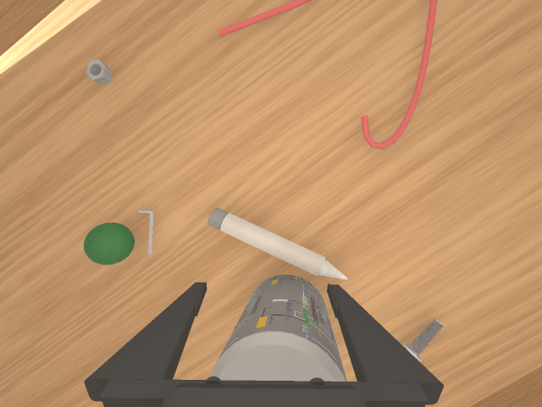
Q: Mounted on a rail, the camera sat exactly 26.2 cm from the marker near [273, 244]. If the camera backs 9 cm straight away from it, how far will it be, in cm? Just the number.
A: 35.2
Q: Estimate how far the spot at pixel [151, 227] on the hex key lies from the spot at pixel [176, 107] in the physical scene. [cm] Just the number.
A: 15.7
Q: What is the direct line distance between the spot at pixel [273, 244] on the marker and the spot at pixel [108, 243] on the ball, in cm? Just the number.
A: 18.2
